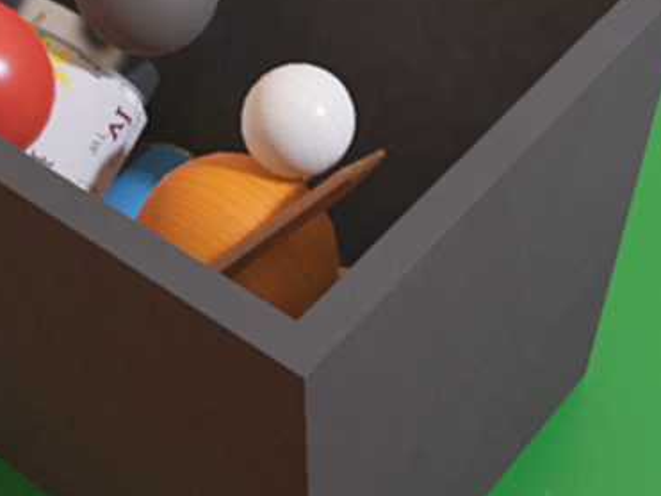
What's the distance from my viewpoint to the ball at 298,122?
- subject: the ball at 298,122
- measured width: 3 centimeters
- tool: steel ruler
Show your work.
Physical span = 3.0 cm (from the question)
Opposite edges: (243, 121), (353, 121)
Span in the image = 353 - 243 = 110 px
Focal length ≈ 1260 px
Distance from the camera = focal length * physical span / span in the image = 1260 * 3.0 / 110 = 34.4 cm
